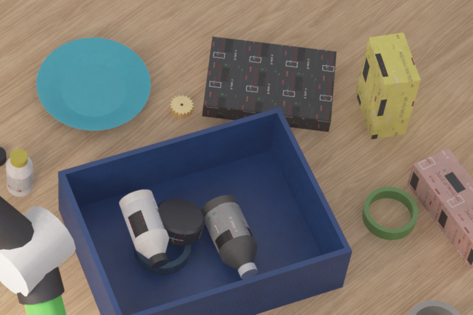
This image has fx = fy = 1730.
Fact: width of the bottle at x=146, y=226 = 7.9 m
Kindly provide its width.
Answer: 7.9 m can't be right. It looks like about 0.06 m.
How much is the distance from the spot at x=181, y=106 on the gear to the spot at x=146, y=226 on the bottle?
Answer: Looks like 0.33 m.
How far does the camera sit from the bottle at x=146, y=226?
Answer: Close to 2.83 m.
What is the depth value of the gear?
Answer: I'd estimate 3.08 m.
